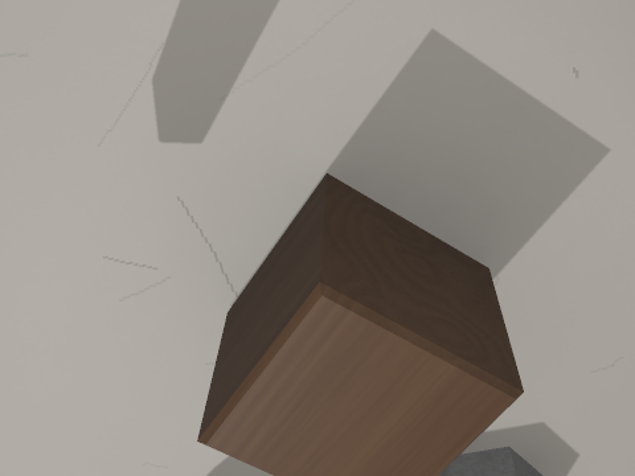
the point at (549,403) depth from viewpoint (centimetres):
17.7
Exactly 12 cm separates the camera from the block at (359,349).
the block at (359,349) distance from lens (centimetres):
12
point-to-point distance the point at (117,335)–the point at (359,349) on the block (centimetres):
7.2
